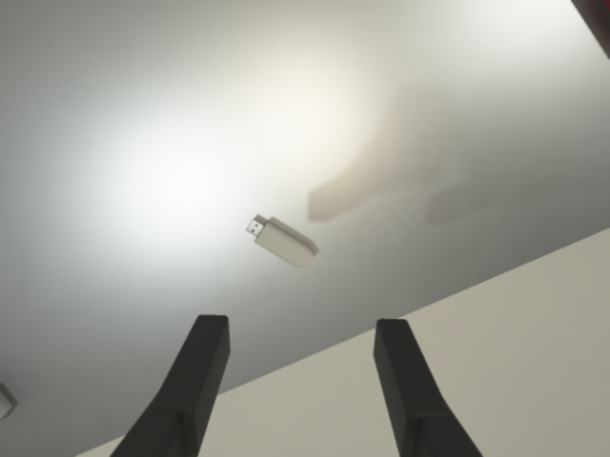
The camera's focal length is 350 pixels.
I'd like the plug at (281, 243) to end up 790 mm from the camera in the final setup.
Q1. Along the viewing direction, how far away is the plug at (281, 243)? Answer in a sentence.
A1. The camera sees the plug at (281, 243) at a depth of 183 mm.

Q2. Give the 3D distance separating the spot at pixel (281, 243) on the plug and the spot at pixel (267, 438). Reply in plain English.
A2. Straight-line distance, the spot at pixel (281, 243) on the plug to the spot at pixel (267, 438): 155 mm.

